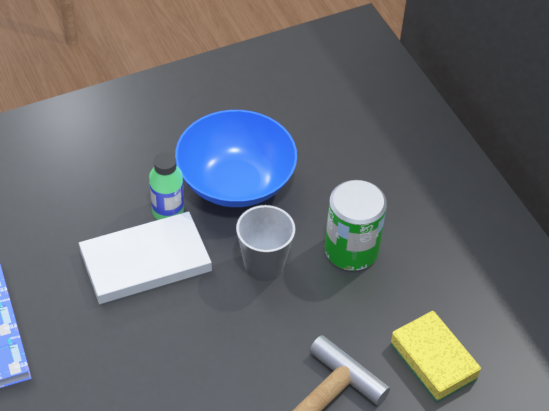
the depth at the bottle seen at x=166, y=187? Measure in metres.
1.56 m

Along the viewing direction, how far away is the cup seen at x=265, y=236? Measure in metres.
1.58 m

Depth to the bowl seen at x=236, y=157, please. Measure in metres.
1.69 m

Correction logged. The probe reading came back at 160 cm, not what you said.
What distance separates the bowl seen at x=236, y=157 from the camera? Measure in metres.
1.6 m

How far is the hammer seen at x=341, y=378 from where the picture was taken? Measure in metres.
1.37 m

